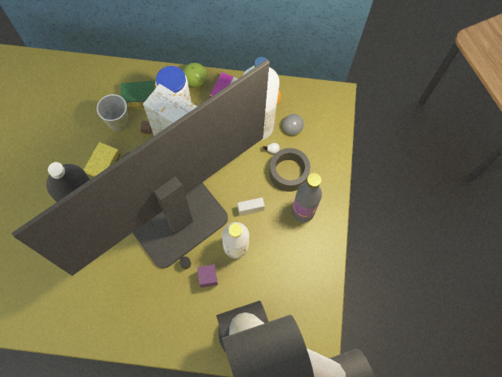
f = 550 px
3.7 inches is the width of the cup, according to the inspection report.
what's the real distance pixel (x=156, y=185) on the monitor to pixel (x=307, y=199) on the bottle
13.9 inches
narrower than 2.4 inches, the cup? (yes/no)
no
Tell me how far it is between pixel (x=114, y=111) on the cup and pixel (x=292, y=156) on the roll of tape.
19.6 inches
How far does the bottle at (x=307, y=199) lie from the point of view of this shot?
50.1 inches
